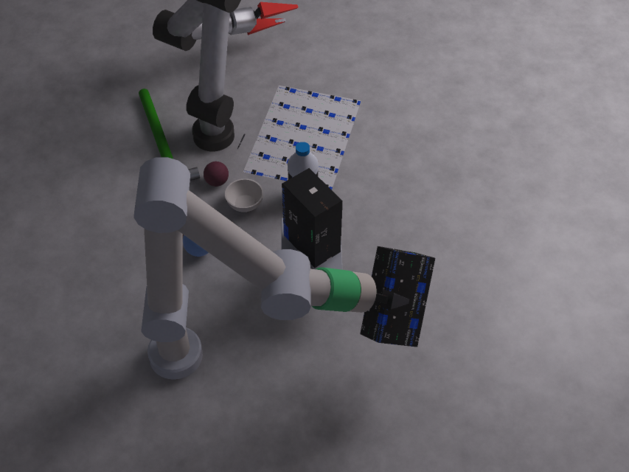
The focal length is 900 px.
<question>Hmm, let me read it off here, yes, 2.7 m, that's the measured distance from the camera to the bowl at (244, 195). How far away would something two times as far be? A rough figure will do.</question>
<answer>5.4 m.</answer>
